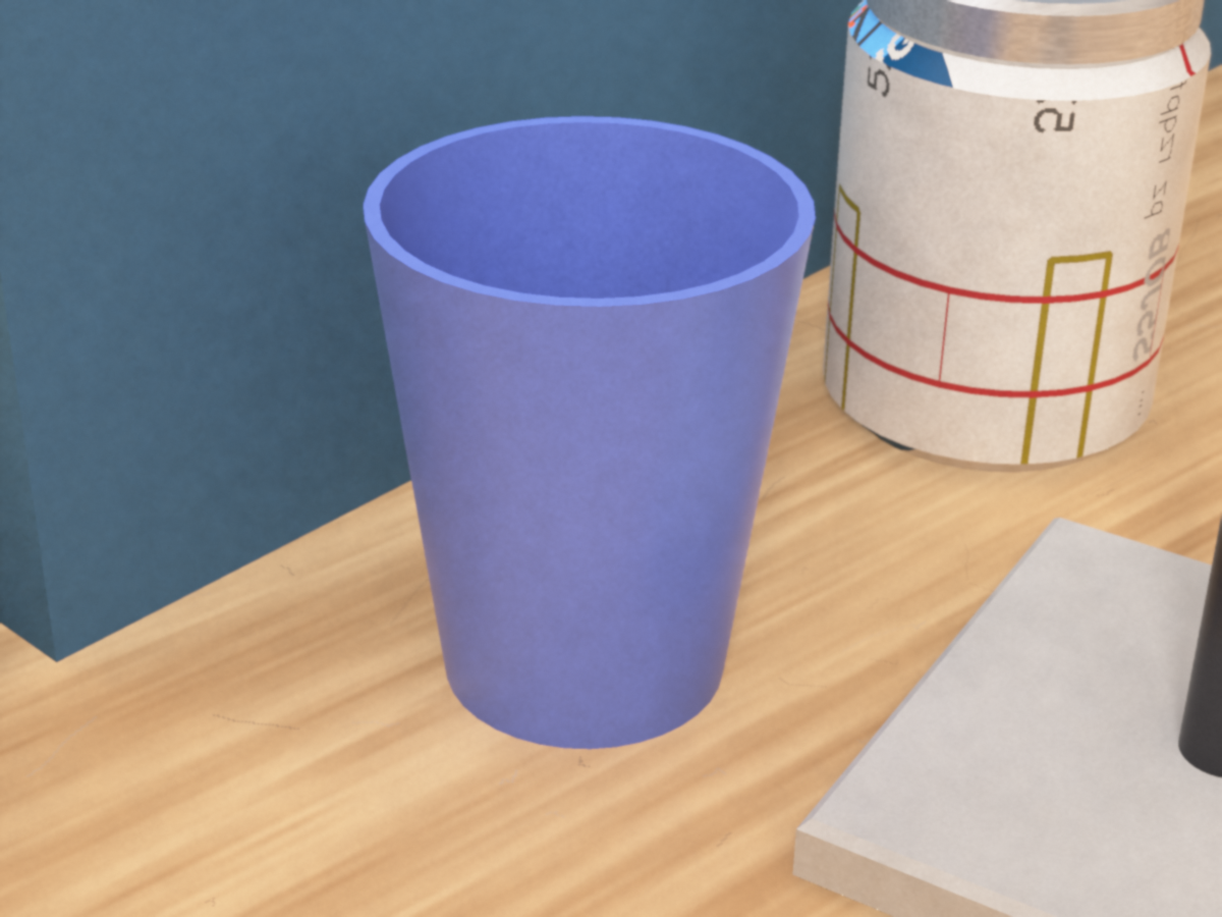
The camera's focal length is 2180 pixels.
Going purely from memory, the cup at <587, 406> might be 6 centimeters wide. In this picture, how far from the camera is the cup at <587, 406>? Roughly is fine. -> 39 centimeters.
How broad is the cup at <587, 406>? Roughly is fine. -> 7 centimeters.
